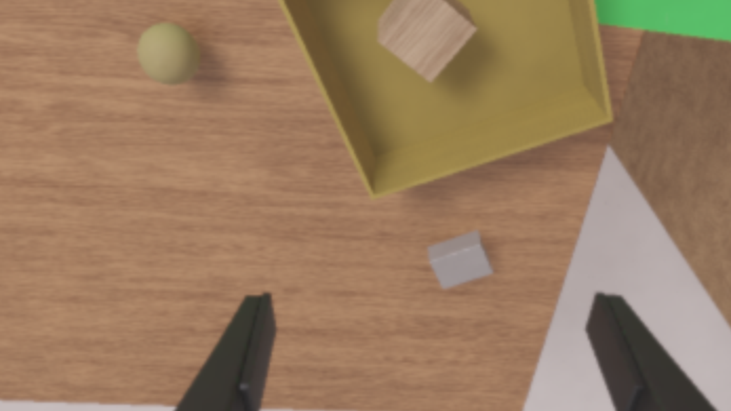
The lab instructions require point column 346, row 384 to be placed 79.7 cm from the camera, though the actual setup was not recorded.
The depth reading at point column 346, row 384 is 66.5 cm.
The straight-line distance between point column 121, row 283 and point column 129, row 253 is 4.2 cm.
